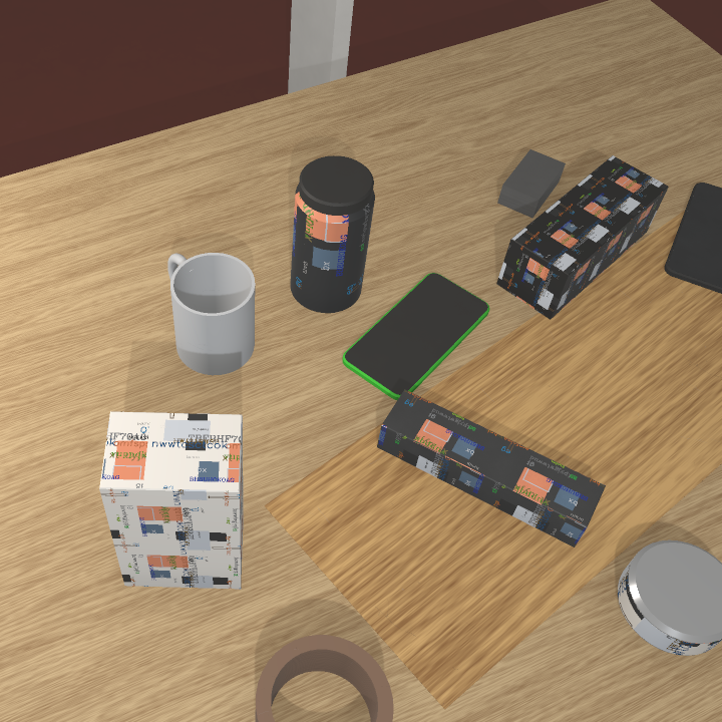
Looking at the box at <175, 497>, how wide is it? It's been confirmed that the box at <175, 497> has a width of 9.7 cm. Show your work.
True size = 9.7 cm (given)
There's nothing to calculate: the width is 9.7 cm.
